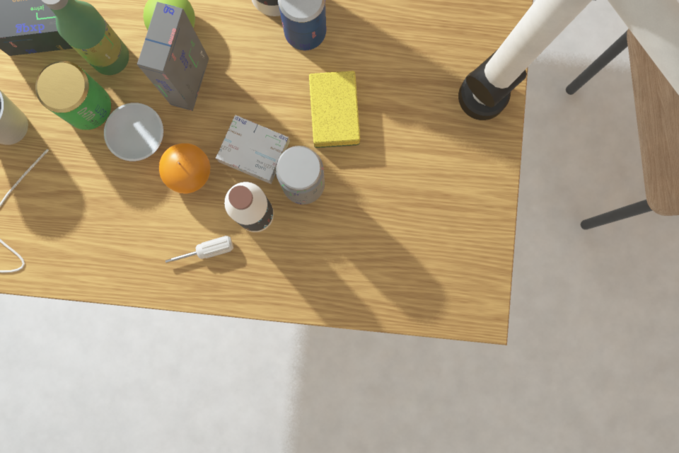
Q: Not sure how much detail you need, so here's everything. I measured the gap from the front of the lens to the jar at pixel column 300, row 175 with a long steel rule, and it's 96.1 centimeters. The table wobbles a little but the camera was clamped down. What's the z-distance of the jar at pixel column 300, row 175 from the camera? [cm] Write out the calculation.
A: Depth = 96.1 cm (given)
No estimate is needed, so the answer is 96.1 cm.
